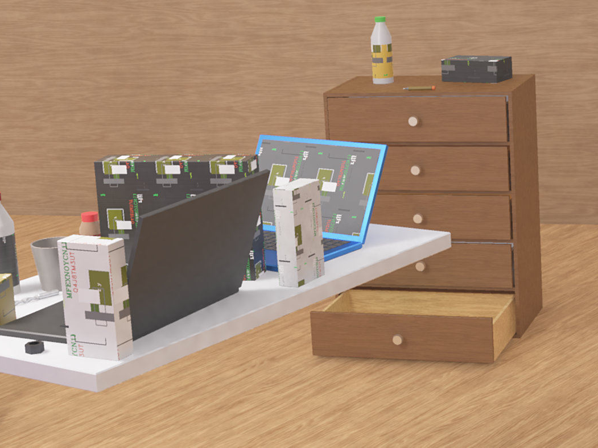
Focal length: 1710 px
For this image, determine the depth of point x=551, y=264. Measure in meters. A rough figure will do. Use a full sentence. Point x=551, y=264 sits 5.4m from the camera.
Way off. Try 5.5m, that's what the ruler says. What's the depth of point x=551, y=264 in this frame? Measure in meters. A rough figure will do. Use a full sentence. Along the camera's viewing axis, point x=551, y=264 is 5.5m out.
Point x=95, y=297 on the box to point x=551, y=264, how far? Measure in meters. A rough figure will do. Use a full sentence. The direct distance between point x=95, y=297 on the box and point x=551, y=264 works out to 3.1m.
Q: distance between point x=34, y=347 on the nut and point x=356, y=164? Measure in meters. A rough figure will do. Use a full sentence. As the crow flies, point x=34, y=347 on the nut to point x=356, y=164 is 0.8m.
